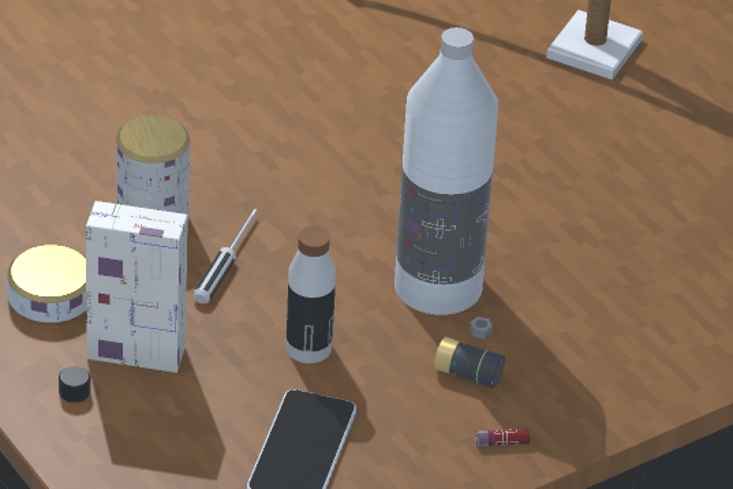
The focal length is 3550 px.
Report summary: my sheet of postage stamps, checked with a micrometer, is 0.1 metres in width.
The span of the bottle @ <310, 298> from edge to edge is 0.04 metres.
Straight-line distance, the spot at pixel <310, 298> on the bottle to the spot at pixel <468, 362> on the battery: 0.17 metres.
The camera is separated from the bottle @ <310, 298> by 3.4 metres.
